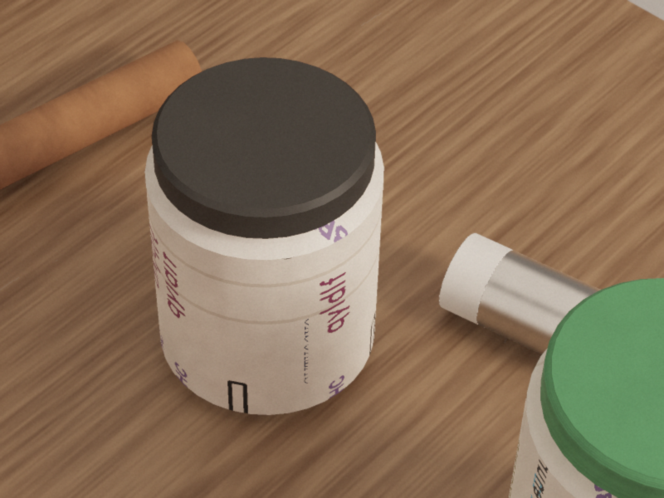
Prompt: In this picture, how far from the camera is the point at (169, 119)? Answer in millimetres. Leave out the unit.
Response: 600

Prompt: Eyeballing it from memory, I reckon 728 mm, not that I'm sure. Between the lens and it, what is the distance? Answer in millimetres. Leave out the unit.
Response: 600

